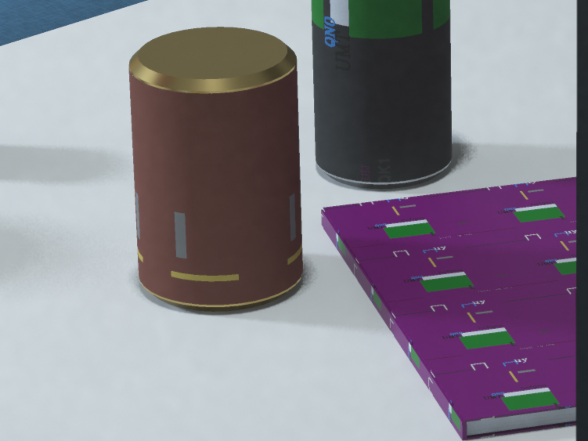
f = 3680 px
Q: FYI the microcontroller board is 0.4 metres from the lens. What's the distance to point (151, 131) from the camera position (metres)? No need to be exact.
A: 1.6 metres
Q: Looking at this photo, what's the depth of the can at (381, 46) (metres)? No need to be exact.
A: 1.7 metres
